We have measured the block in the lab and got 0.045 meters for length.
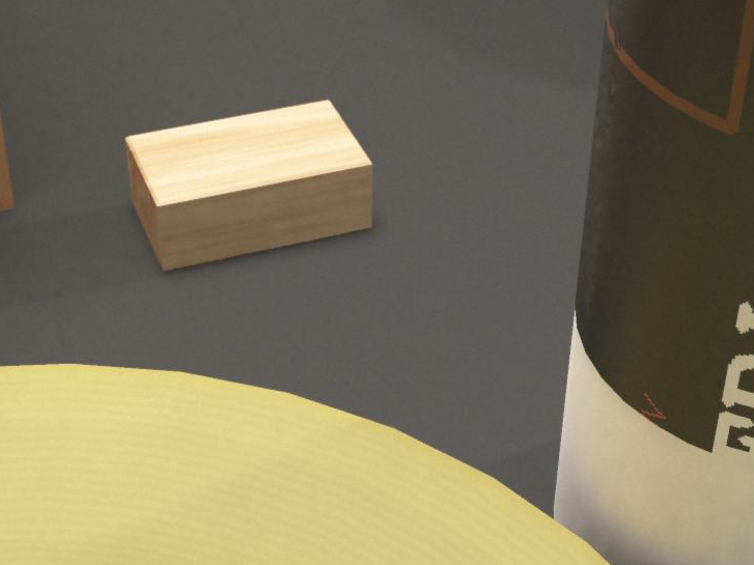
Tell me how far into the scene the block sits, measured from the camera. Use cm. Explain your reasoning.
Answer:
True size = 4.5 cm (as stated)
Endpoints: (134, 206), (370, 162)
Size in the image = sqrt((370 - 134)^2 + (206 - 162)^2) = 240 px
Focal length ≈ 1580 px
Distance from the camera = focal length * true size / size in the image = 1580 * 4.5 / 240 = 29.6 cm
